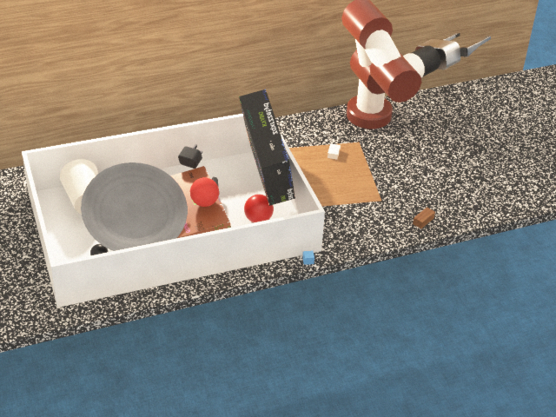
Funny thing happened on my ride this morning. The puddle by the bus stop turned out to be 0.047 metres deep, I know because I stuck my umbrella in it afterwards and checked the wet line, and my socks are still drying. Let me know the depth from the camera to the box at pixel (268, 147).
Maybe 2.27 metres.
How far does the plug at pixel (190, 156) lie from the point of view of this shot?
Roughly 2.42 metres.
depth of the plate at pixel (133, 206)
Looks like 2.31 metres.
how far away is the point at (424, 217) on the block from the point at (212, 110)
0.82 metres
